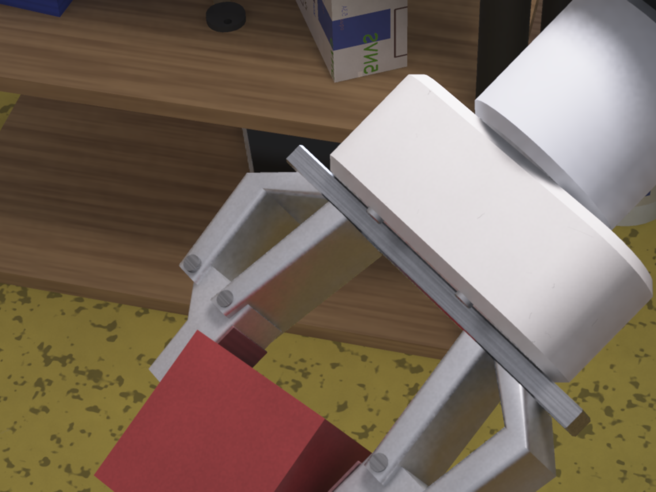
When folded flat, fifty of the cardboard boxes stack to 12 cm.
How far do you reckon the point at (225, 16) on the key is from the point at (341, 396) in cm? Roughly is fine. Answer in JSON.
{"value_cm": 20}
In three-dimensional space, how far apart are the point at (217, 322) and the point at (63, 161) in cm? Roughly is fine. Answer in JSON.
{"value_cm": 55}
